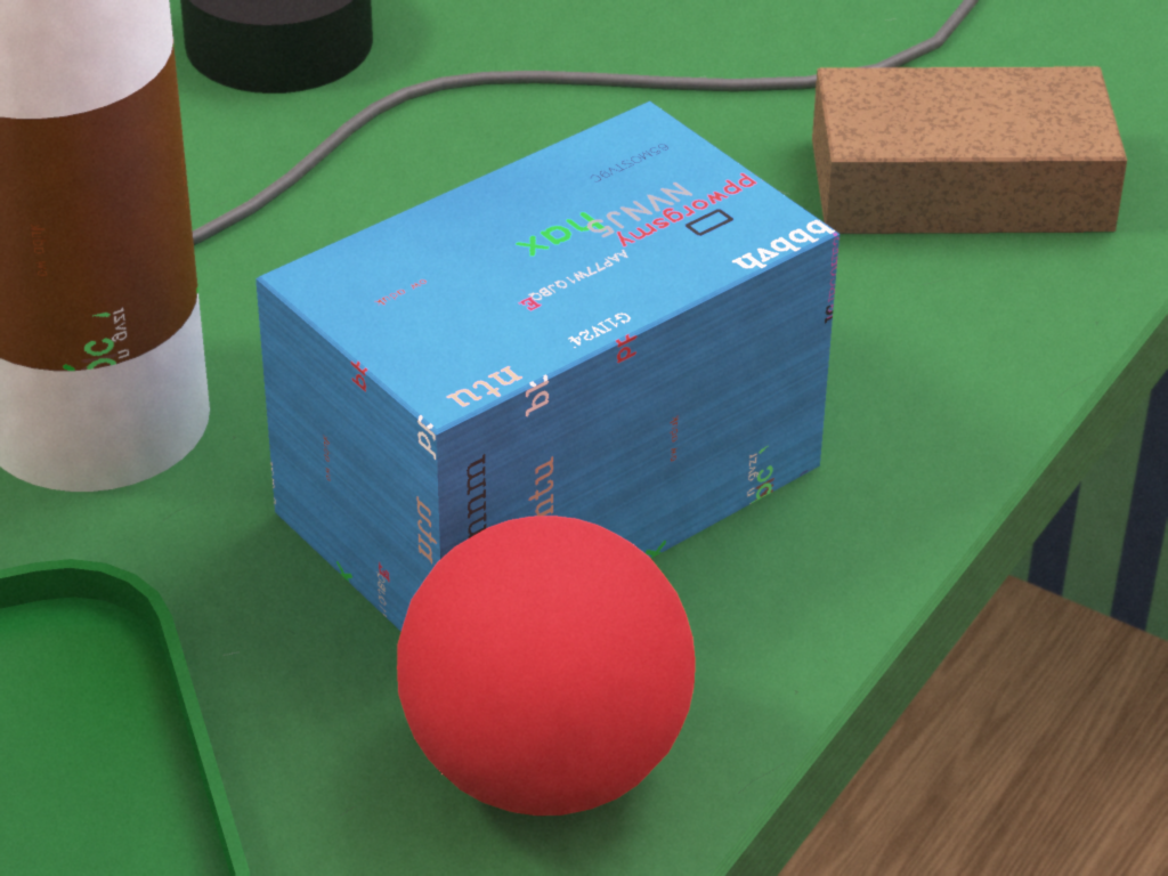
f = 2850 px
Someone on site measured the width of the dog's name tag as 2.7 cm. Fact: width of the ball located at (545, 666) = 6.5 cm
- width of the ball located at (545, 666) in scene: 6.5 cm.
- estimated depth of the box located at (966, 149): 79.7 cm.
